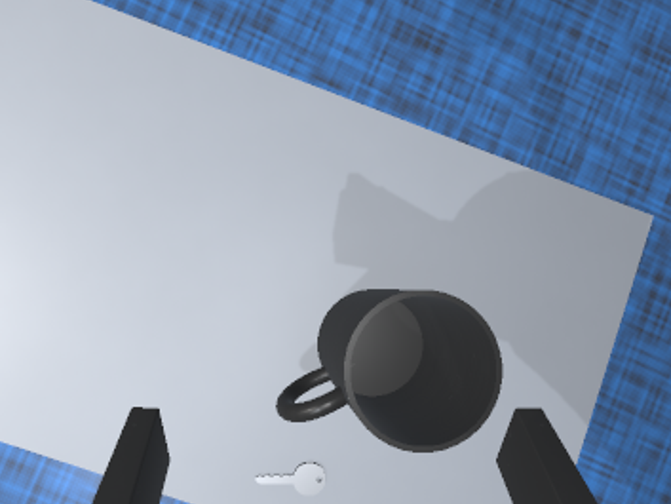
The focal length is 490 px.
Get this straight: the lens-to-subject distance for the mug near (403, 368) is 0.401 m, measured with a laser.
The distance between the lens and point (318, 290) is 0.4 m.
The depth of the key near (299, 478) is 0.383 m.
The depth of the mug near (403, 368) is 0.401 m.
